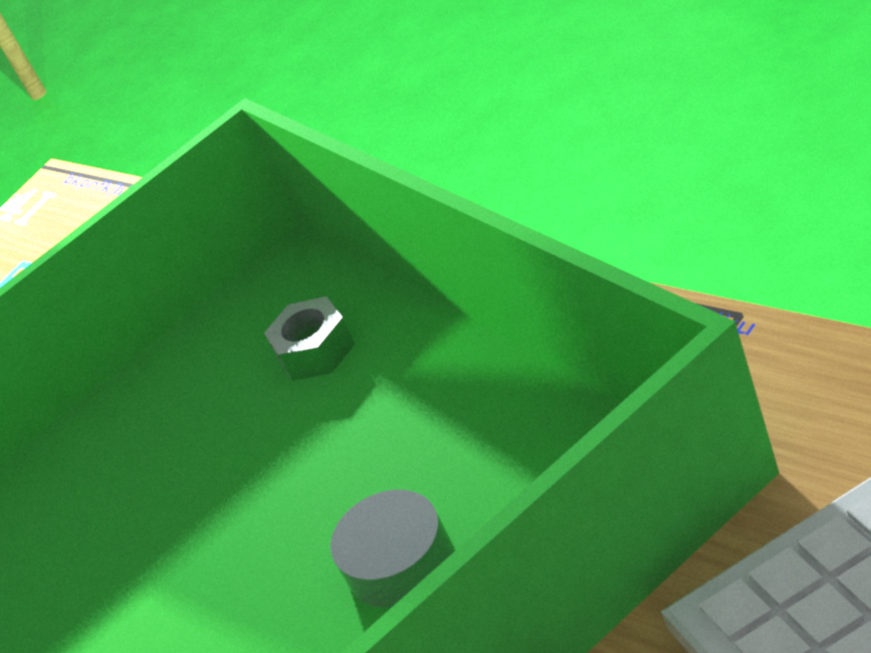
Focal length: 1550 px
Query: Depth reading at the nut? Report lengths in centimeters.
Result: 66.9 cm
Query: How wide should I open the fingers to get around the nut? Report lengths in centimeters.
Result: 3.2 cm
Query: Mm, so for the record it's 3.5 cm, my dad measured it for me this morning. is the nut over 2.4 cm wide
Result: yes
